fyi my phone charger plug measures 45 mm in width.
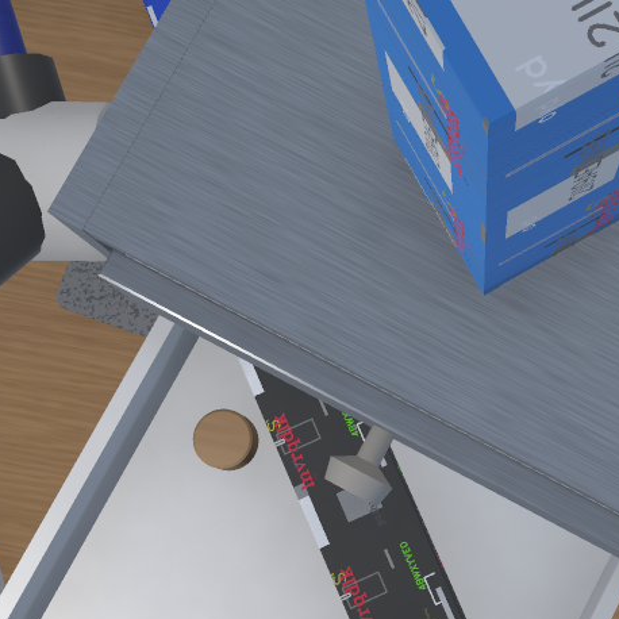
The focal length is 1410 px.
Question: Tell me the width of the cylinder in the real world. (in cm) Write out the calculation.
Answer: Depth: about 66.3 cm
Opposite edges: (193, 439), (257, 439)
Apparent size = 257 - 193 = 64 px
True size = depth * apparent size / focal length = 66.3 * 64 / 1410 = 3.0 cm
